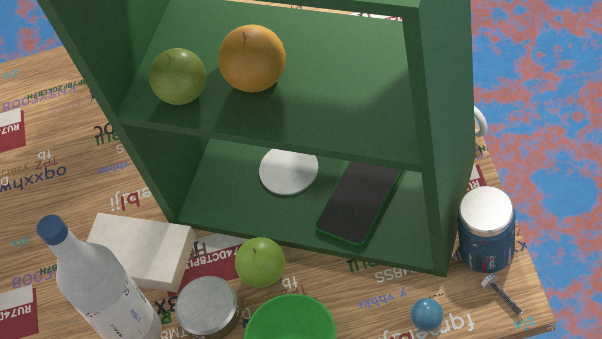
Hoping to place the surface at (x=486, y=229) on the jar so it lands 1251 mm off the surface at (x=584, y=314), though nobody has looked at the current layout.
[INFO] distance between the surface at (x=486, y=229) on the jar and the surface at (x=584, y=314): 1062 mm.
